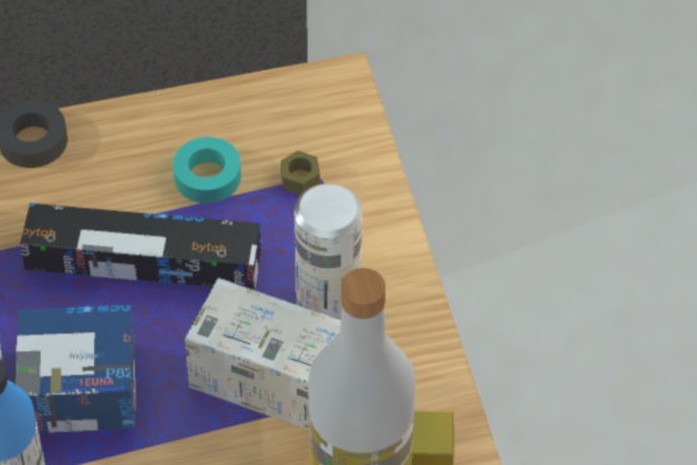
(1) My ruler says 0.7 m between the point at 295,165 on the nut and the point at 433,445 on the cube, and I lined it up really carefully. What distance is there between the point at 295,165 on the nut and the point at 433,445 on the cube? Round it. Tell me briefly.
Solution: I'll go with the given 0.7 m.
